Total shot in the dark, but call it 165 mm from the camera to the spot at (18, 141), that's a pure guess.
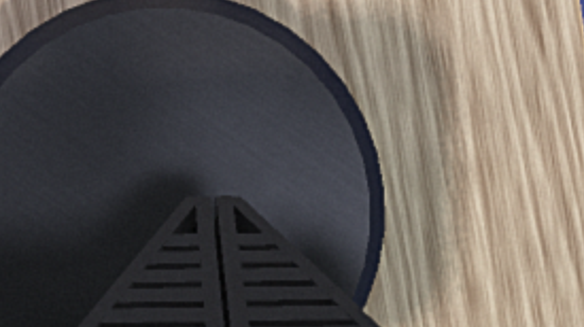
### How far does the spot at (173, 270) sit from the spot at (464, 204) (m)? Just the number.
0.112

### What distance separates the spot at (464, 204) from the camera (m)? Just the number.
0.244

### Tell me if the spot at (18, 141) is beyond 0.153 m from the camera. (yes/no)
yes

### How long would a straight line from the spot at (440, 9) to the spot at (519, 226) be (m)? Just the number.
0.051

